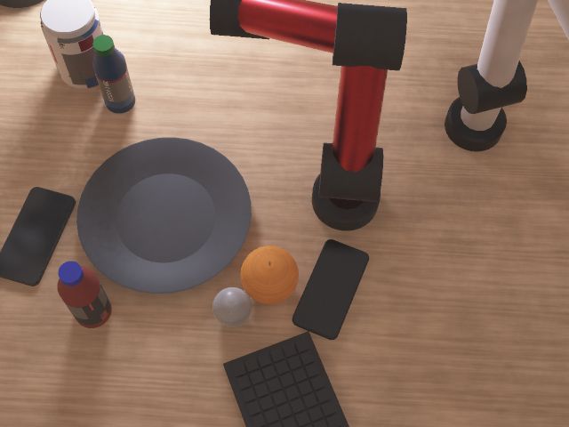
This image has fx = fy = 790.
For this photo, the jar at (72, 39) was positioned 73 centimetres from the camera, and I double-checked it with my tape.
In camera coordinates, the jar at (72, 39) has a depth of 73 centimetres.
